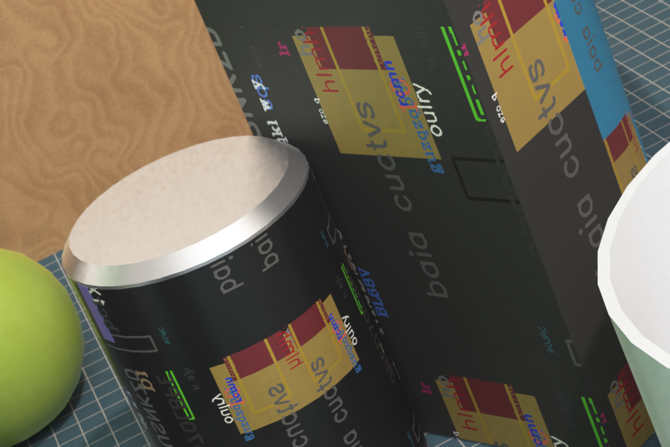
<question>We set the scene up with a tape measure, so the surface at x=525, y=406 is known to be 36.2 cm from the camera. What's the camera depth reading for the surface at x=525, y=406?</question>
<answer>36.2 cm</answer>
